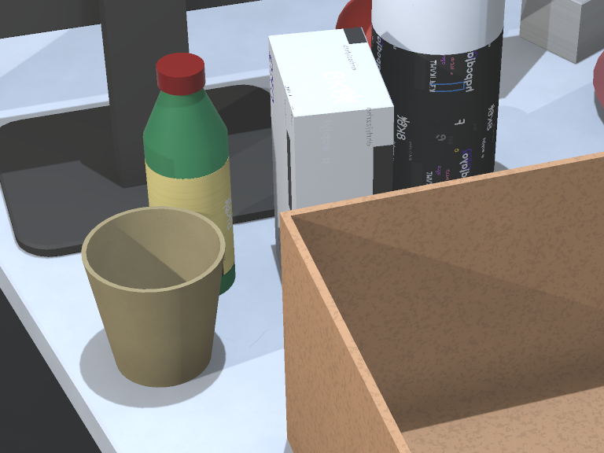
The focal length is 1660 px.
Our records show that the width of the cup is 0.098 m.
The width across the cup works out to 0.098 m.
